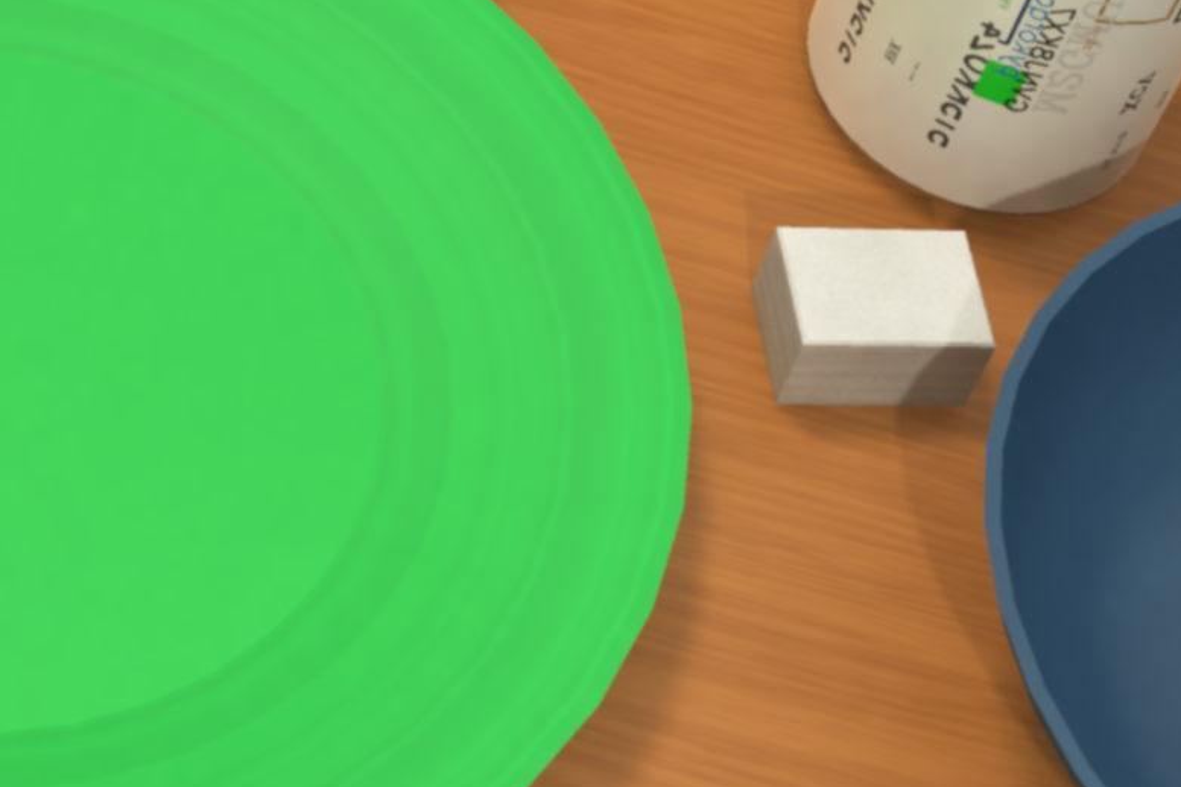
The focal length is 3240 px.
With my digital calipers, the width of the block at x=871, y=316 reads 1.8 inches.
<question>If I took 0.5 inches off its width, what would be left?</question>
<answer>Going by the figure you gave, it's 1.3 inches.</answer>
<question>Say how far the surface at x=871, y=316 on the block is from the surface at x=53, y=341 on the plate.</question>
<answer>It comes to 6.3 inches.</answer>
